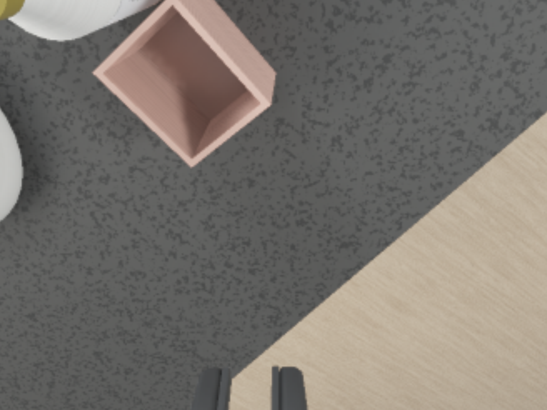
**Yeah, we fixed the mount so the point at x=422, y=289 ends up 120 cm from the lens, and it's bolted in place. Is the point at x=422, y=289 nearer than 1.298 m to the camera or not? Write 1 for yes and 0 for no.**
1

